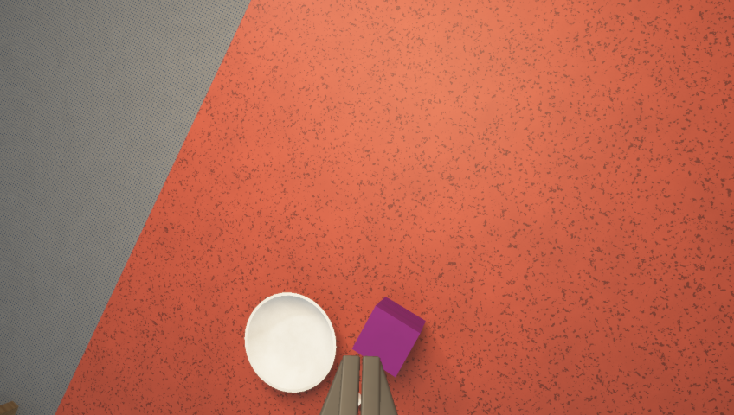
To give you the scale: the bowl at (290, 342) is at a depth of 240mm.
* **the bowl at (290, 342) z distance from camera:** 240mm
